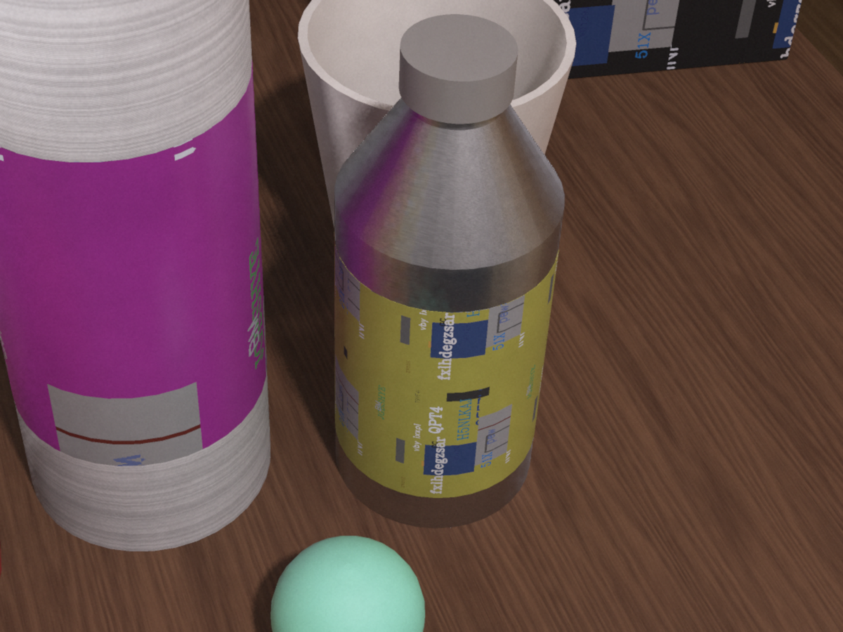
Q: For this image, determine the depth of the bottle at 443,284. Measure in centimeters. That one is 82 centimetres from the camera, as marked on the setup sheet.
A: 82 centimetres from the camera.
